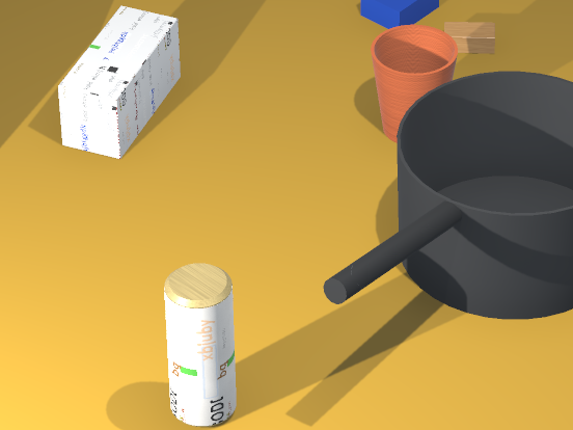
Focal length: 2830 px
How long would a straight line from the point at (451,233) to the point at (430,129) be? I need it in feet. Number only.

0.5

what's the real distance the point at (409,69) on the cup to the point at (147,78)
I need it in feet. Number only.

0.8

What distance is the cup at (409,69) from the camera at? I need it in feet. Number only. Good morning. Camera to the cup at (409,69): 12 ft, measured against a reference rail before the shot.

12

